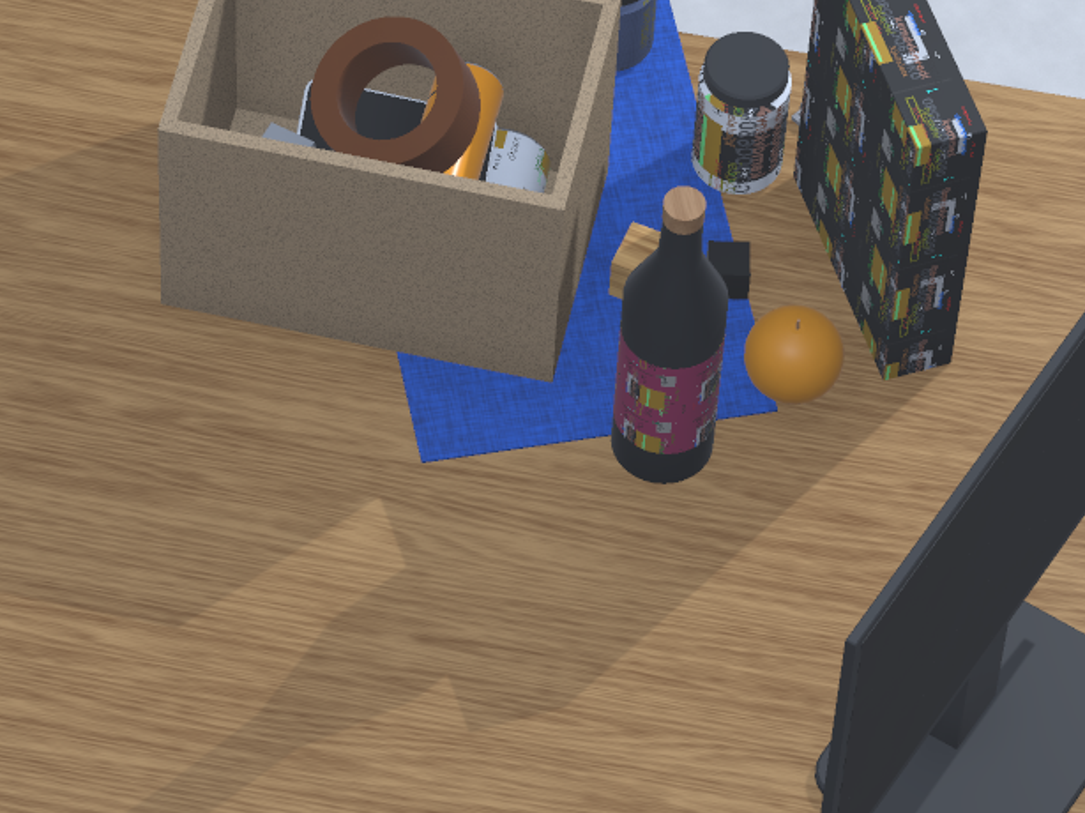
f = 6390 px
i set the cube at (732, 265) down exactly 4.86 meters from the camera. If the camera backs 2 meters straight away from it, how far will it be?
6.86 meters.
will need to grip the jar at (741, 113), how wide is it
Around 0.07 meters.
